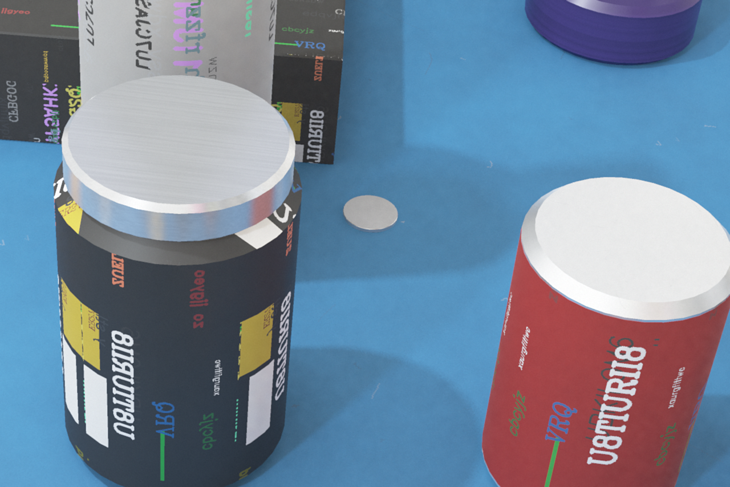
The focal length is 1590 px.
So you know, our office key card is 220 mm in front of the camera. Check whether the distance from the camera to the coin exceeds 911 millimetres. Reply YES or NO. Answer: NO.
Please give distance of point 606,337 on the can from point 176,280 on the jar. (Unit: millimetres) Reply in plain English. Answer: approx 139 millimetres
